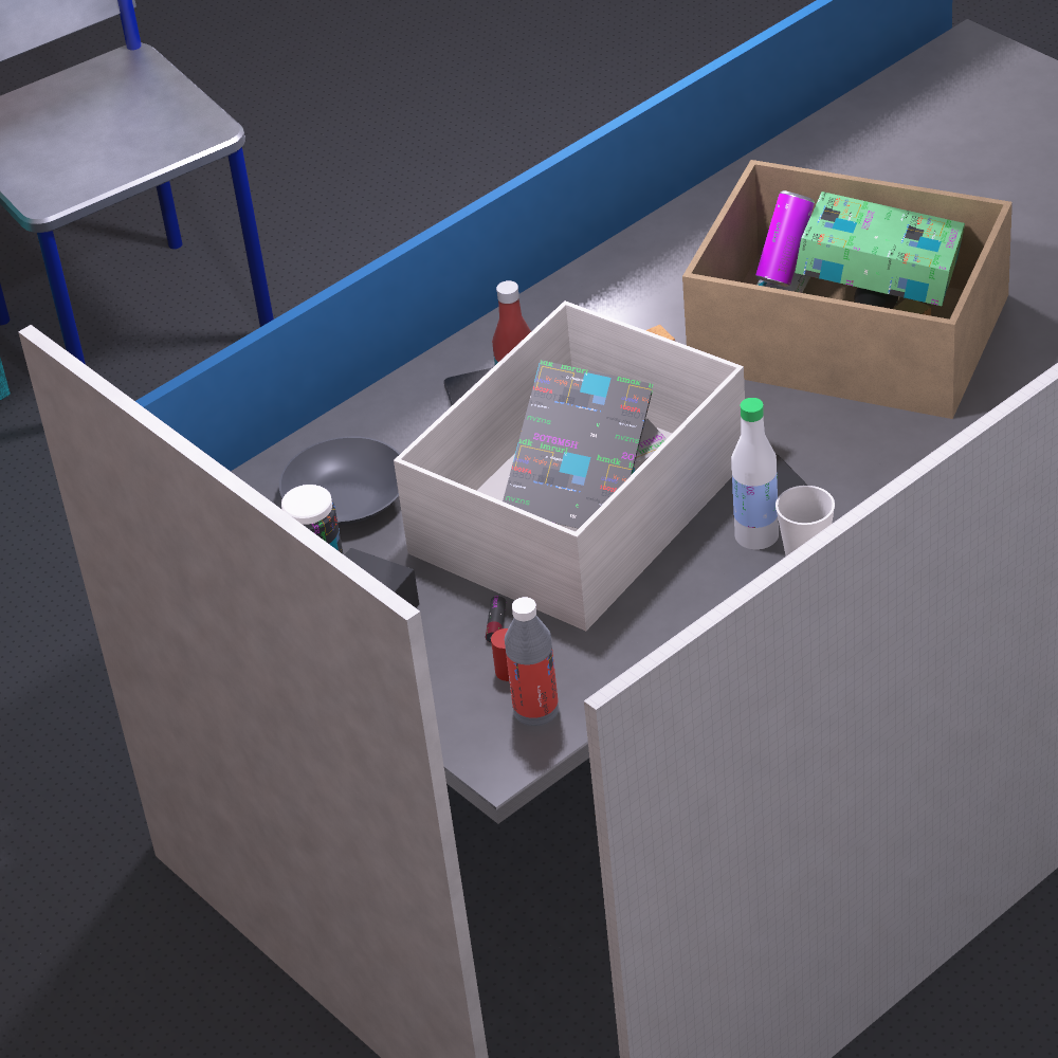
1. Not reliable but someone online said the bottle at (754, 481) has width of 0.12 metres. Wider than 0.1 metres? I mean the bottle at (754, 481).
no
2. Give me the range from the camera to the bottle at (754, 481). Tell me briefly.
The camera is separated from the bottle at (754, 481) by 3.71 metres.
